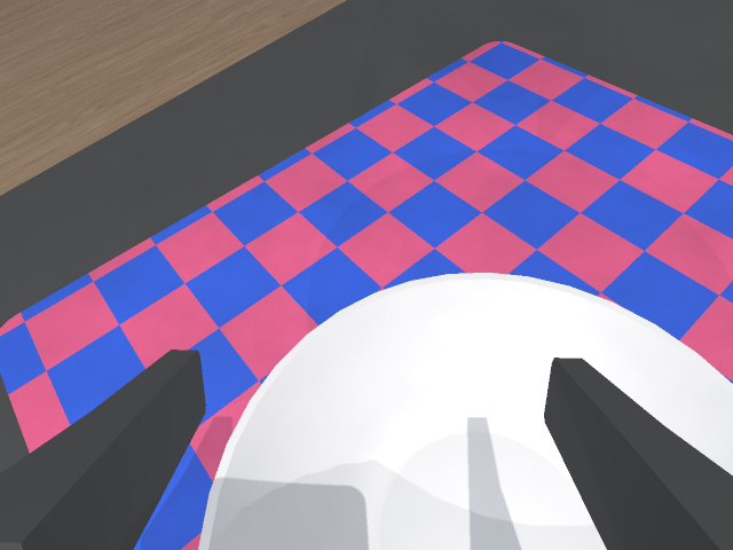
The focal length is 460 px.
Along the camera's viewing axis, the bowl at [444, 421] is 0.184 metres out.
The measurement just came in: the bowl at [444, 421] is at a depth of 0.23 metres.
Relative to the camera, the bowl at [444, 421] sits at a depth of 0.23 metres.
